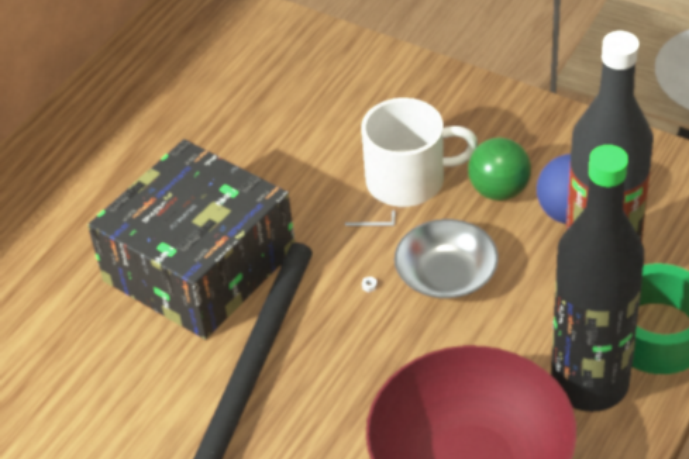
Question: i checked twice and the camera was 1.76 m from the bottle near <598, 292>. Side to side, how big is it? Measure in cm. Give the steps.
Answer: Depth ≈ 176.0 cm (as stated)
Edge pixels: (555, 276), (641, 281)
Apparent span = √((641 − 555)² + (281 − 276)²) = 86 px
Focal length ≈ 1540 px
Actual span = depth × apparent span ÷ focal length = 176.0 × 86 ÷ 1540 = 9.8 cm
